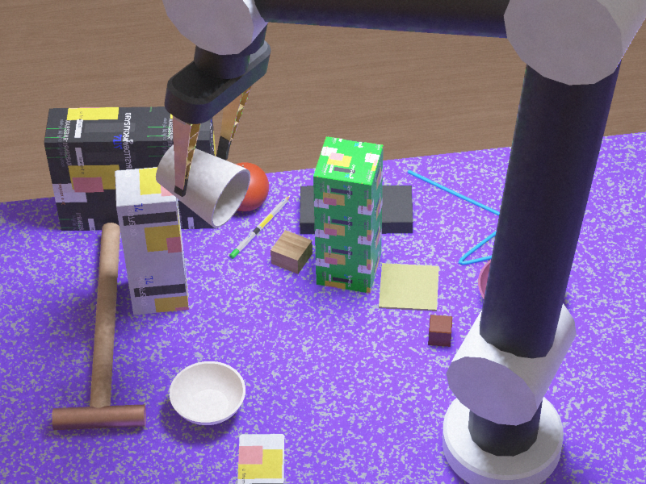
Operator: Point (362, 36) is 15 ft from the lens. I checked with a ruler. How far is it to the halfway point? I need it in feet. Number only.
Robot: 7.5
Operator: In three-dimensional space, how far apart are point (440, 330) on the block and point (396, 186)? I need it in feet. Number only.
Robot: 1.1
